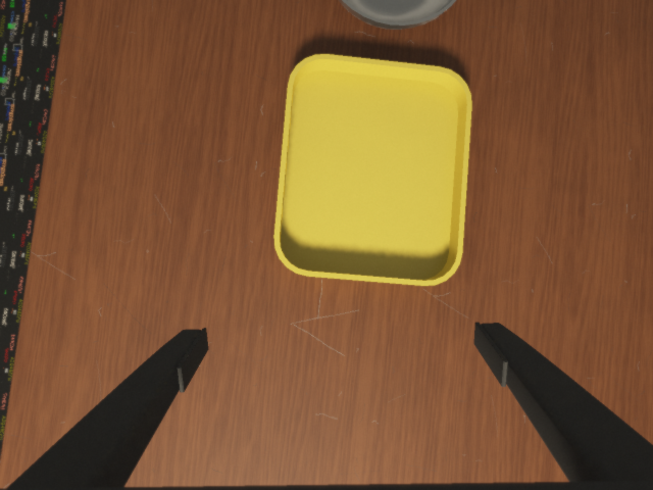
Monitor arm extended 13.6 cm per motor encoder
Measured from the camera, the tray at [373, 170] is 45.5 cm away.
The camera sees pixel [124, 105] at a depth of 44.6 cm.
